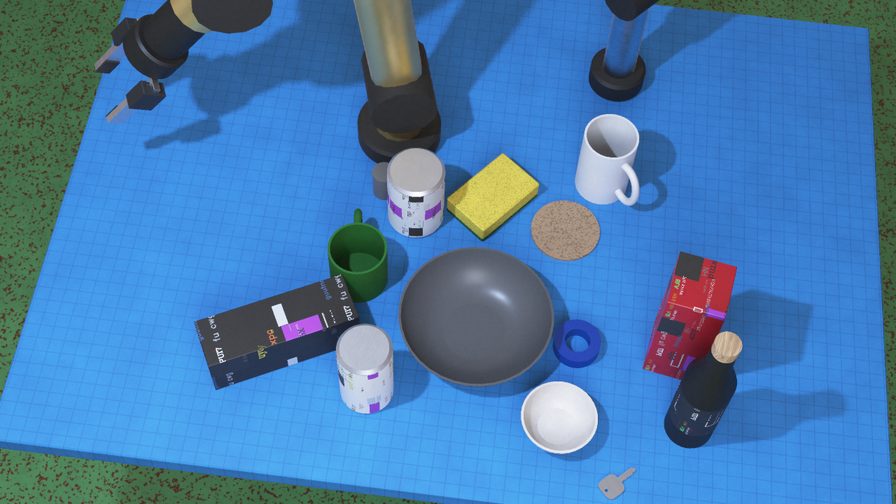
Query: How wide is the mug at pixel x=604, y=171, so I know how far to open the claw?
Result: 0.2ft
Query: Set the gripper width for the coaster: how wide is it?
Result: 0.3ft
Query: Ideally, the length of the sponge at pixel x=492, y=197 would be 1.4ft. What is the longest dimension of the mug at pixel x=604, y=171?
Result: 0.4ft
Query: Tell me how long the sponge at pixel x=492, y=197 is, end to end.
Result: 0.4ft
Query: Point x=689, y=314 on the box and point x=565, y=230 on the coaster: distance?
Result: 0.9ft
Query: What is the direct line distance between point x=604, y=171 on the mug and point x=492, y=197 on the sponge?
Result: 0.5ft
